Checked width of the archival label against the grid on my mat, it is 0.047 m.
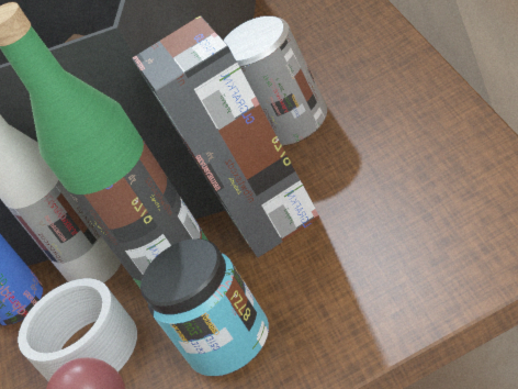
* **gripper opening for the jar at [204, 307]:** 0.074 m.
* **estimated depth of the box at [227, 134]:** 0.866 m.
